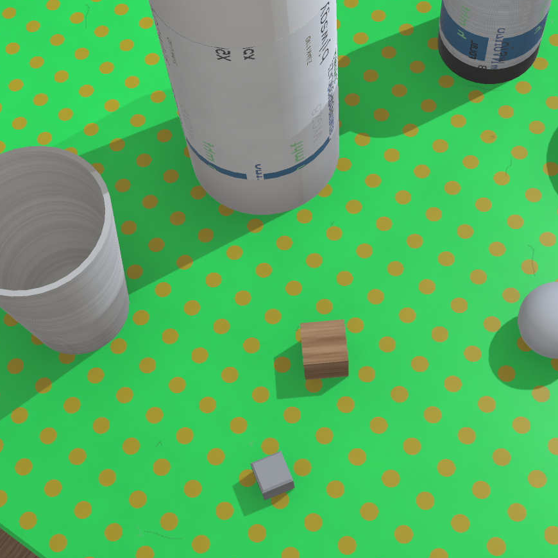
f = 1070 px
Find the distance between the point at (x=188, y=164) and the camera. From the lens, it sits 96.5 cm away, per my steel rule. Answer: 96.5 cm
